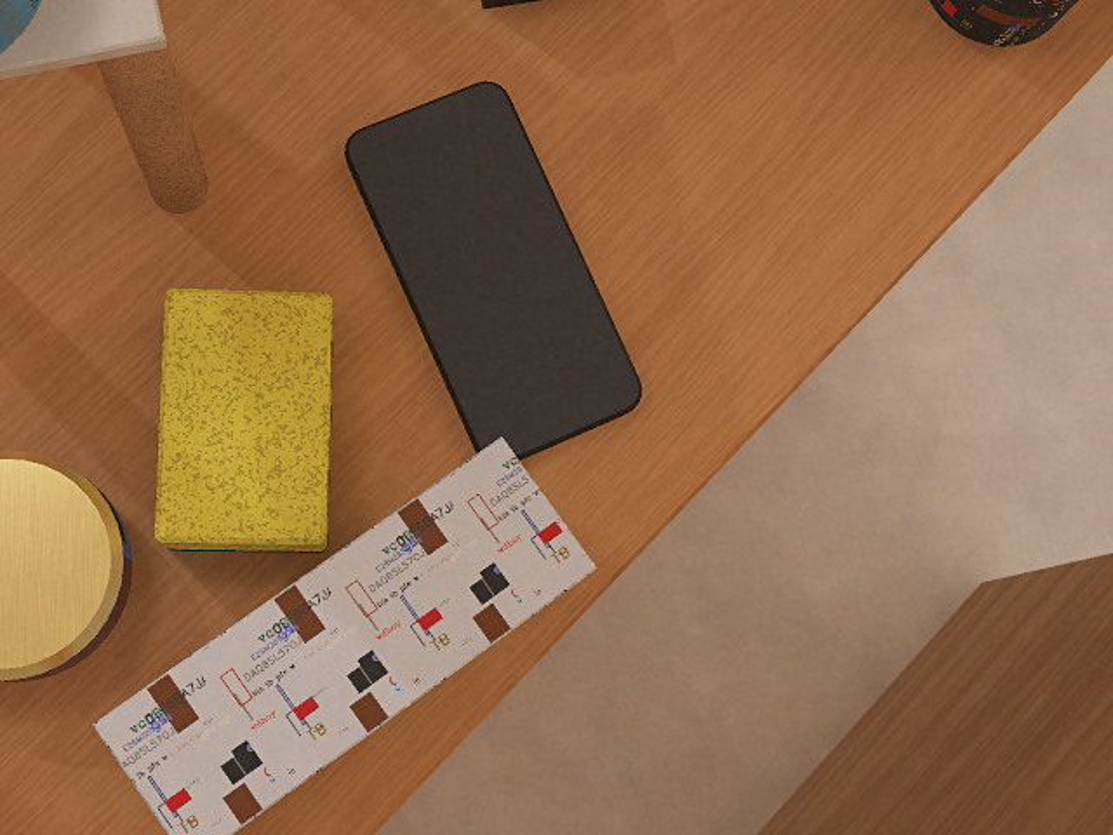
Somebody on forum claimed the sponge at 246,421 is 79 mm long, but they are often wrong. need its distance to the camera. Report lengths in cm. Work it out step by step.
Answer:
Actual size ≈ 9.8 cm
Opposite edges: (240, 550), (247, 291)
Apparent size = √((247 − 240)² + (550 − 291)²) = 259 px
Focal length ≈ 1790 px
Depth = focal length × actual size ÷ apparent size = 1790 × 9.8 ÷ 259 = 67.7 cm
